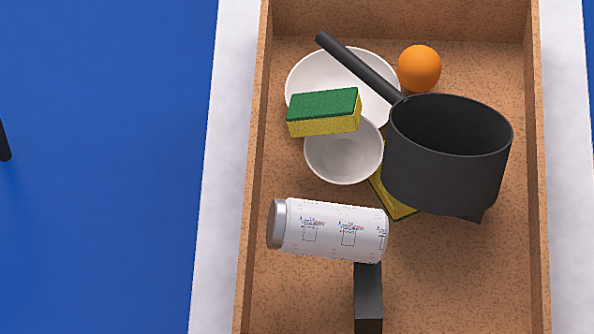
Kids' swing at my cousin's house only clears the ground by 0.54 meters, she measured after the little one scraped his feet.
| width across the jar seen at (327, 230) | 0.07 meters |
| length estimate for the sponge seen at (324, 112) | 0.1 meters |
